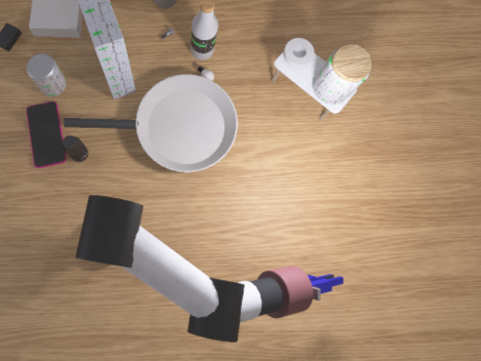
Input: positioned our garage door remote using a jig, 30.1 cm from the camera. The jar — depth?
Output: about 97.1 cm
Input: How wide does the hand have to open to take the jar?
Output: about 8.3 cm
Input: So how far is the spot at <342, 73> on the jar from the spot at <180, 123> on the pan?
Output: about 40.6 cm
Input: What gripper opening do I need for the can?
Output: about 6.2 cm
